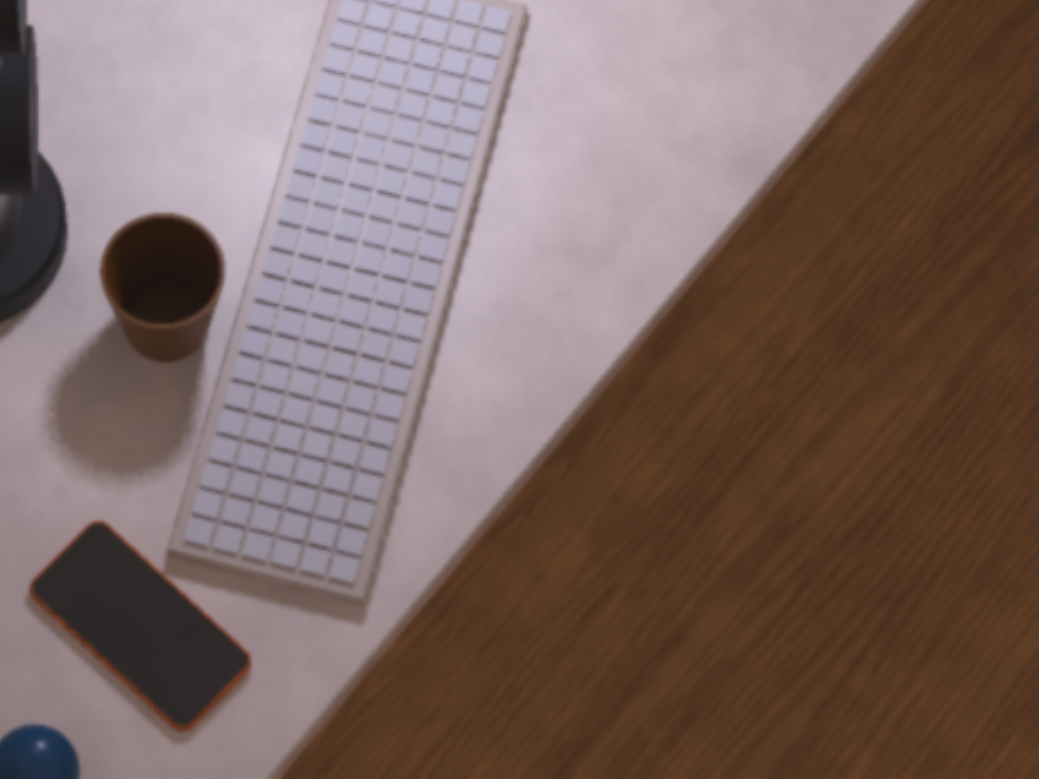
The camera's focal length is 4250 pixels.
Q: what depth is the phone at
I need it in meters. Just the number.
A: 2.68
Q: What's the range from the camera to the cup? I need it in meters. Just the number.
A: 2.78
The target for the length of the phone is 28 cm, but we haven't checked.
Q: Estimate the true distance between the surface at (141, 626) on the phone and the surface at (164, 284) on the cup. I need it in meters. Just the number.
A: 0.23
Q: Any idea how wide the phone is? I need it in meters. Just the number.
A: 0.07
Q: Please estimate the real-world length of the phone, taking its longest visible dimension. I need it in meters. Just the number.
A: 0.14
